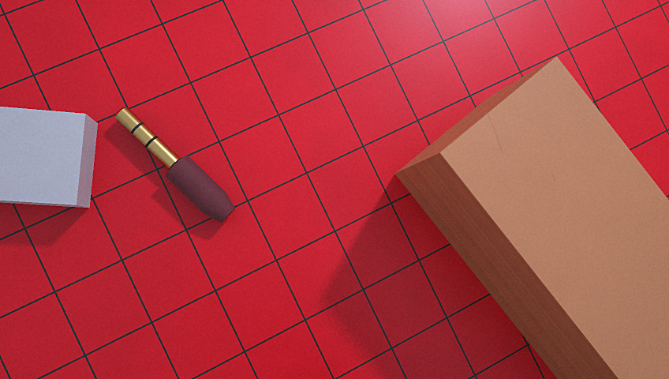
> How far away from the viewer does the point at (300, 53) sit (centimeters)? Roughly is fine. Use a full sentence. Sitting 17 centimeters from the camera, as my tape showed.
In camera coordinates, the point at (300, 53) has a depth of 17 centimeters.
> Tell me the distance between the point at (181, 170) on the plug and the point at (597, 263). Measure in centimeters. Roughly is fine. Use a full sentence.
Taking depth into account, the point at (181, 170) on the plug and the point at (597, 263) are 11 centimeters apart.
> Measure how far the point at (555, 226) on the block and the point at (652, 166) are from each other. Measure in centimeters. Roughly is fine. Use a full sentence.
A straight line from the point at (555, 226) on the block to the point at (652, 166) would be 7 centimeters long.
